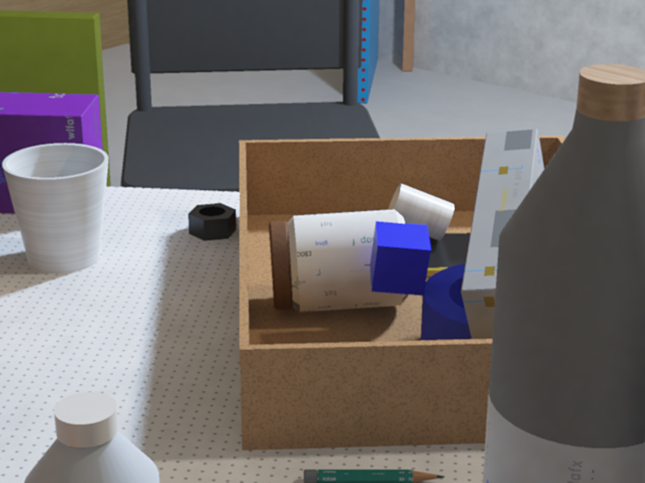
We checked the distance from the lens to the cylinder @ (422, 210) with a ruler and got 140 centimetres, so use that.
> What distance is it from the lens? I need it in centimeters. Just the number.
140
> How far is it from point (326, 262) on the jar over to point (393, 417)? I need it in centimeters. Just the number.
22.1
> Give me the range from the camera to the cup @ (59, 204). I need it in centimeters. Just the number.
133.4
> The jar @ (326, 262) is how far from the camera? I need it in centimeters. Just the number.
123.2
